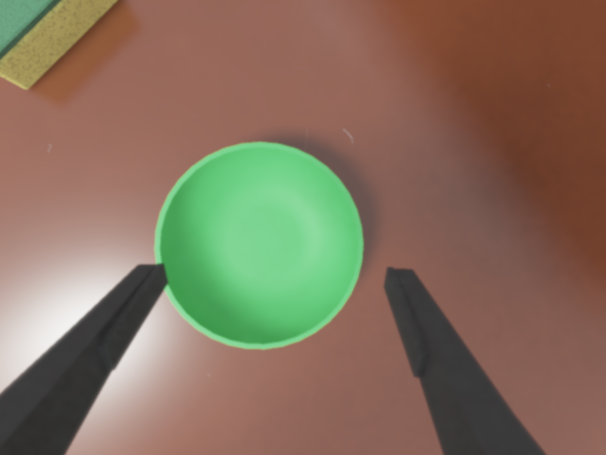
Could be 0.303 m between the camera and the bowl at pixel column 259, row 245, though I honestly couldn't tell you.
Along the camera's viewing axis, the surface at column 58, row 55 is 0.221 m out.
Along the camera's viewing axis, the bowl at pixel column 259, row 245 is 0.241 m out.
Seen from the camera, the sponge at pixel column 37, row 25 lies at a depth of 0.196 m.
